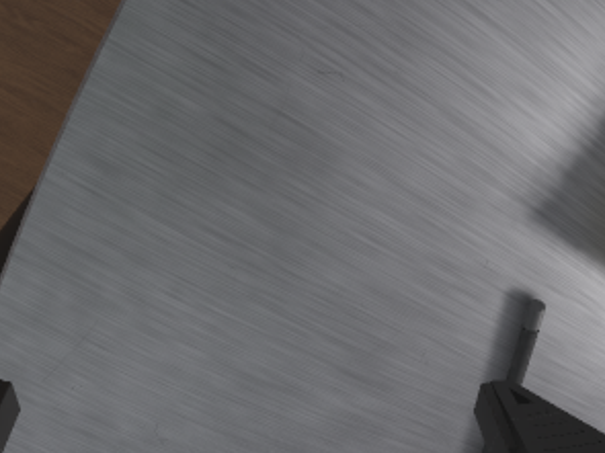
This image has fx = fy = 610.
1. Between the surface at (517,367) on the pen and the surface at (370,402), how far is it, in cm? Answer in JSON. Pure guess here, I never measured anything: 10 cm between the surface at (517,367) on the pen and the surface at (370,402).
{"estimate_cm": 7}
